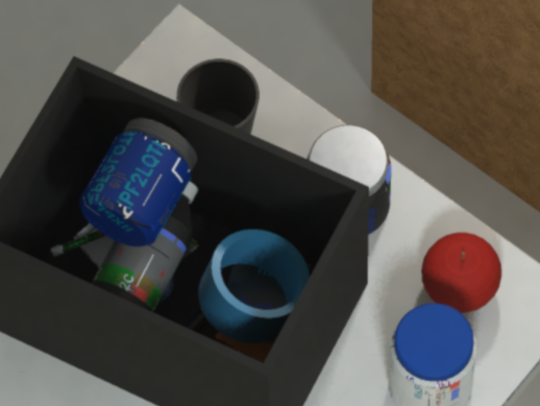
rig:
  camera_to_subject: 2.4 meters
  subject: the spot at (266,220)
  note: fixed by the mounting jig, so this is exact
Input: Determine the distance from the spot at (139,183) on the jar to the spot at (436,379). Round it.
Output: Going straight from the spot at (139,183) on the jar to the spot at (436,379) covers 0.3 meters.
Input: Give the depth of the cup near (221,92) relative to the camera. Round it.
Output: The distance between the lens and the cup near (221,92) is 2.5 meters.
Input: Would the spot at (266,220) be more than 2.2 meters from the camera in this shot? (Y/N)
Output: Y.
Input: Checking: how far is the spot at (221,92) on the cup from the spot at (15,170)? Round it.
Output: The straight-line distance between the spot at (221,92) on the cup and the spot at (15,170) is 0.3 meters.
